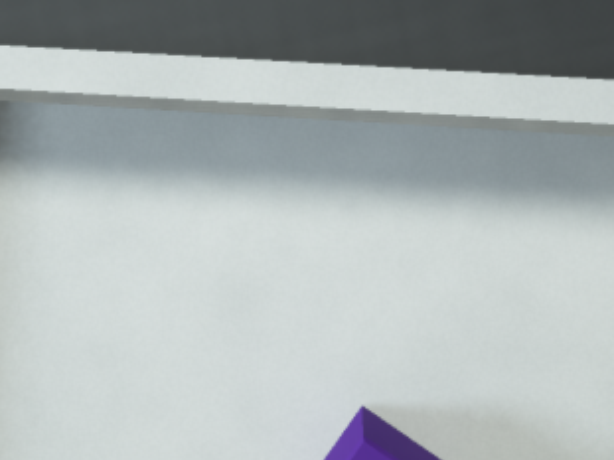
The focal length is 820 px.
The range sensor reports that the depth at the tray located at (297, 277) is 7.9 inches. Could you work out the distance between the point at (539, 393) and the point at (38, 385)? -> 4.9 inches.
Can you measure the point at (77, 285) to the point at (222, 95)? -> 2.6 inches.
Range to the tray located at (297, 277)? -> 7.9 inches.
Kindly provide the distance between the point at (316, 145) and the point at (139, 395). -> 3 inches.
